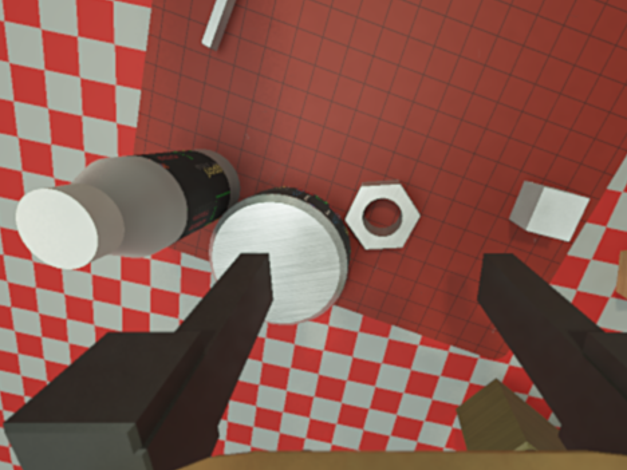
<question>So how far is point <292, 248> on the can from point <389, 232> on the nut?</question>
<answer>approx. 61 millimeters</answer>
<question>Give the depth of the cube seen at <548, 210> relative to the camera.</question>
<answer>approx. 164 millimeters</answer>
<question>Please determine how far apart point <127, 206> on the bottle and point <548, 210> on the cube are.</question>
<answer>approx. 205 millimeters</answer>
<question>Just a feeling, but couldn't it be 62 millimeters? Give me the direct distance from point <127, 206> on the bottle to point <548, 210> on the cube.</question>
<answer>approx. 205 millimeters</answer>
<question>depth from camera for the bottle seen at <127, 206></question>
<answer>approx. 140 millimeters</answer>
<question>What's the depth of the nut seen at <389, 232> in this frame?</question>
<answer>approx. 199 millimeters</answer>
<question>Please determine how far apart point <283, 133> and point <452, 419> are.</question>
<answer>approx. 253 millimeters</answer>
